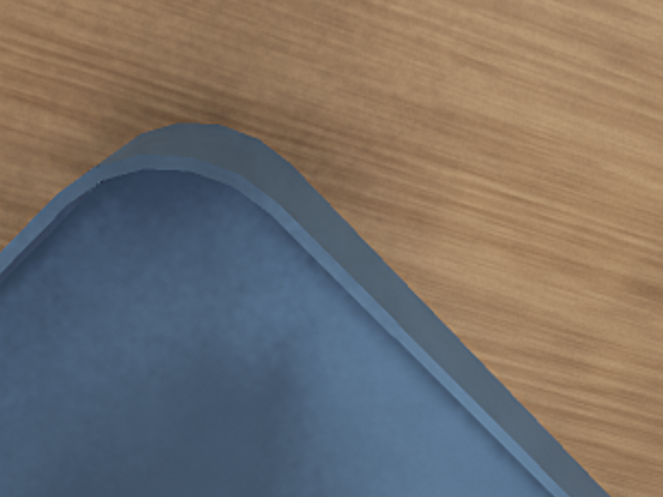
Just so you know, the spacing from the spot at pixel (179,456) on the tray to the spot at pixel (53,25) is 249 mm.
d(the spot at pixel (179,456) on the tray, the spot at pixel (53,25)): 249 mm
